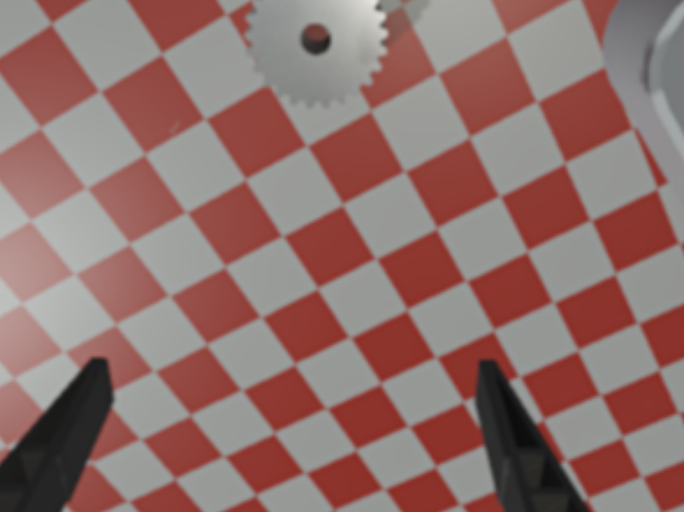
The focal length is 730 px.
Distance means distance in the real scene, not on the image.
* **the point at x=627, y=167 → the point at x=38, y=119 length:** 18.3cm
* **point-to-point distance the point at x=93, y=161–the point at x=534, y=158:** 13.8cm
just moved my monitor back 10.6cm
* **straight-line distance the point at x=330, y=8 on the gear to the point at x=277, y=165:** 5.8cm
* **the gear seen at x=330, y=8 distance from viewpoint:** 18.5cm
